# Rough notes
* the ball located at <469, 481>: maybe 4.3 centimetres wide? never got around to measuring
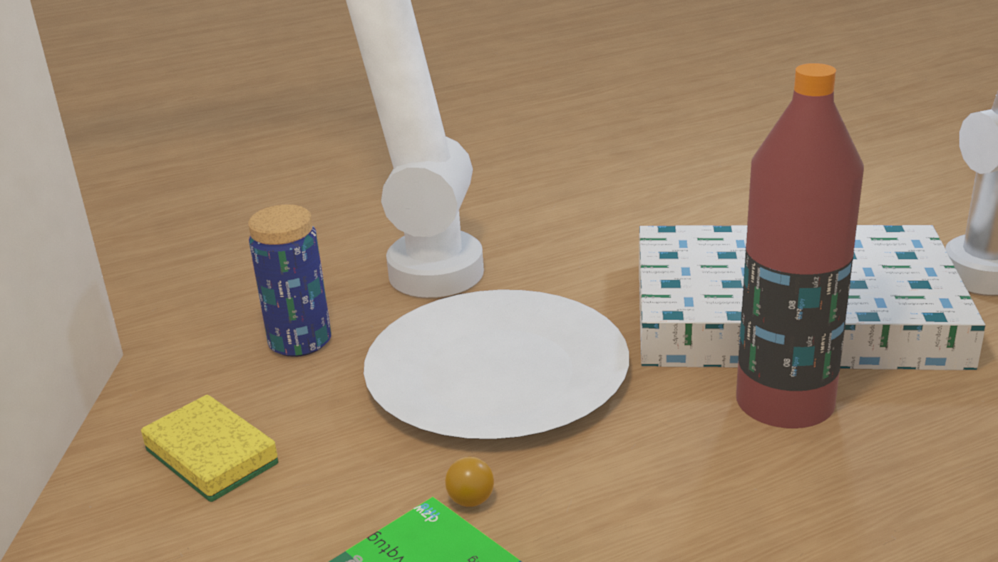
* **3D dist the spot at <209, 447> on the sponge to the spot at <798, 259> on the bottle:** 51.7 centimetres
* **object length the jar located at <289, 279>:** 15 centimetres
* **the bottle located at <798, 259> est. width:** 8.5 centimetres
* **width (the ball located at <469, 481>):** 3.9 centimetres
